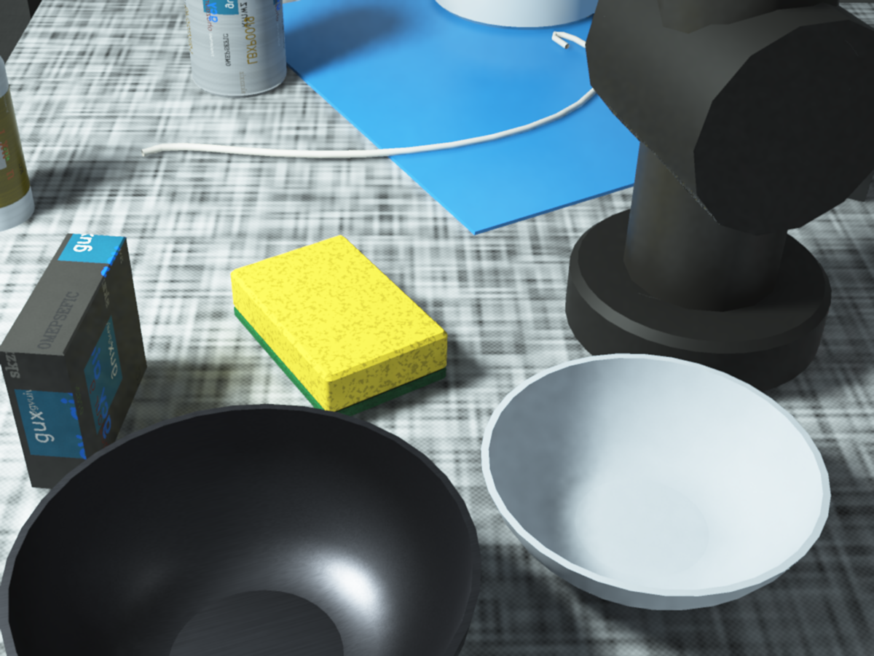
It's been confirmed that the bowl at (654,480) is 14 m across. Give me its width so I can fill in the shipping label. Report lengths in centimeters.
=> That 14 m doesn't fit this picture. I'd estimate 13.8 cm.
